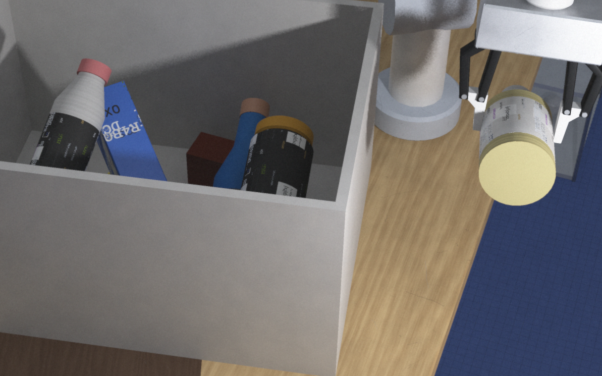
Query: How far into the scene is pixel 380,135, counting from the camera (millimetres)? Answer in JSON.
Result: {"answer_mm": 1395}
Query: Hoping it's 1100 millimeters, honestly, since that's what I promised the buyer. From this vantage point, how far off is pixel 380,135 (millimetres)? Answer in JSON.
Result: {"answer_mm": 1395}
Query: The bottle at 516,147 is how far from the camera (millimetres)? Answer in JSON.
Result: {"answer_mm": 995}
